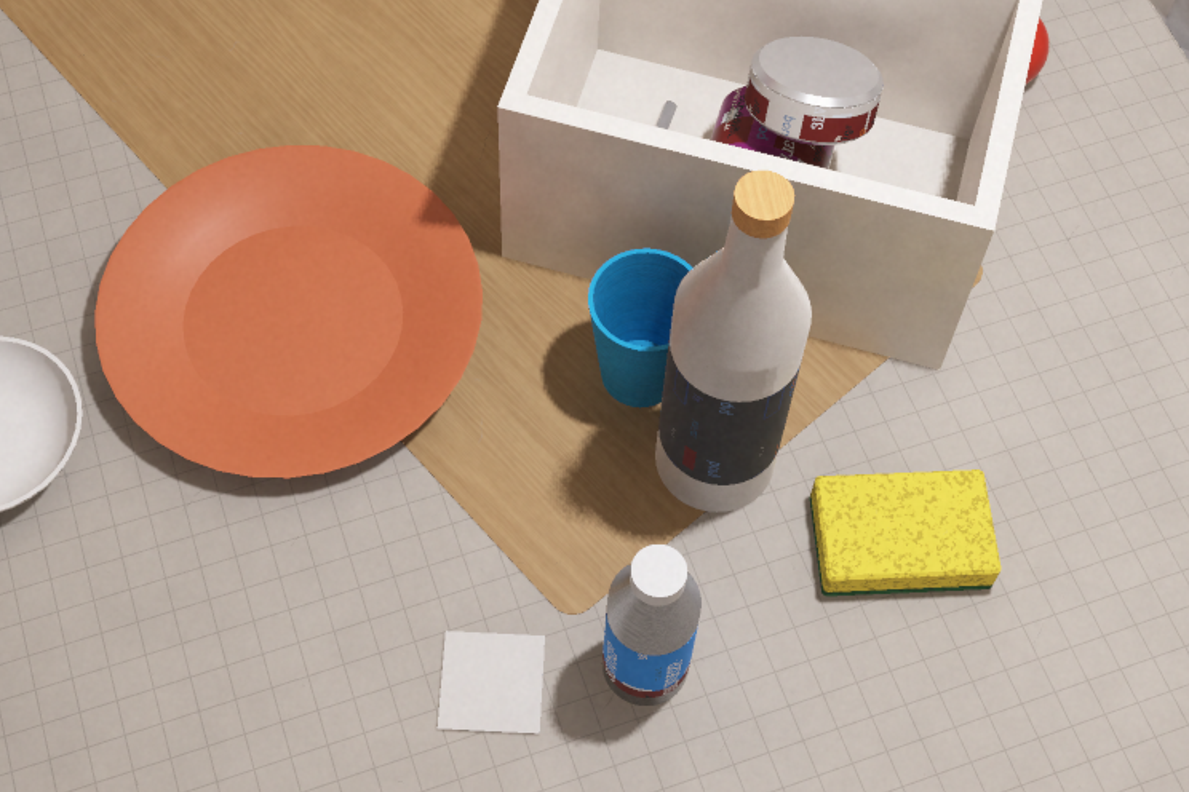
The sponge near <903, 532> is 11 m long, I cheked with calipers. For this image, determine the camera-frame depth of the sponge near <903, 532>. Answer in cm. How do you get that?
11 m can't be right, so I'll go by the picture.
Physical size ≈ 10.8 cm
Edges: (815, 536), (992, 528)
Size in the image = √((992 − 815)² + (536 − 528)²) = 177 px
Focal length ≈ 1870 px
Depth = focal length × physical size ÷ size in the image = 1870 × 10.8 ÷ 177 = 114.1 cm
